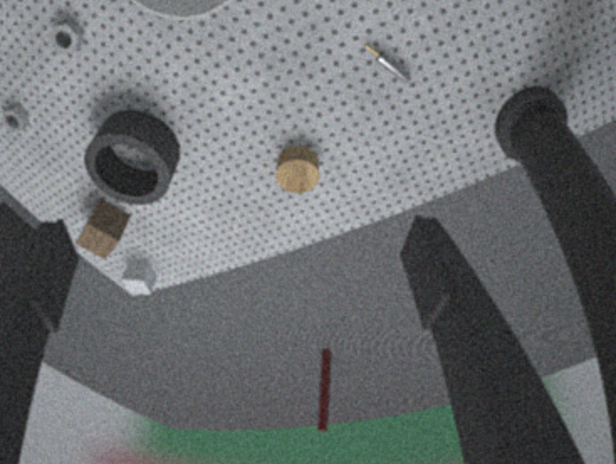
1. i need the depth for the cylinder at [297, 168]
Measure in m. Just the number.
0.427
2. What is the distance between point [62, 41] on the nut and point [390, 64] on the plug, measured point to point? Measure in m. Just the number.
0.33
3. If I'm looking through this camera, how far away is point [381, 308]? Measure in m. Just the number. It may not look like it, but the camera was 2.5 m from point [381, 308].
2.5
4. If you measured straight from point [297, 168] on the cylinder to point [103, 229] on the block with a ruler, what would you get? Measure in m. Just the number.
0.271
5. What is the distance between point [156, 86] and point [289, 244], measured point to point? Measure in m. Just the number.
0.28
